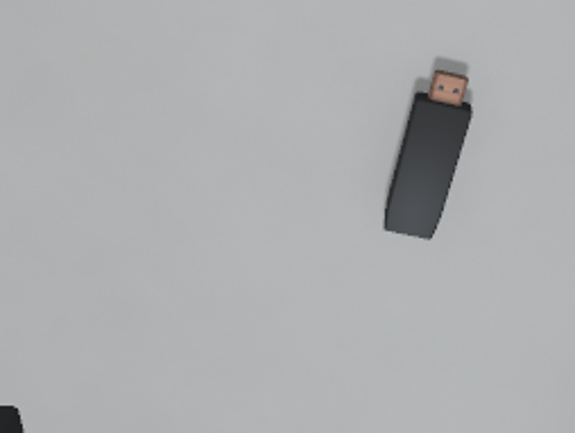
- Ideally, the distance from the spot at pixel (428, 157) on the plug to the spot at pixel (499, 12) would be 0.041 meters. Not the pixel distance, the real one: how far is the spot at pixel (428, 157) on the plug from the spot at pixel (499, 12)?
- 0.038 meters
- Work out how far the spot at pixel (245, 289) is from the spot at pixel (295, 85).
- 0.061 meters
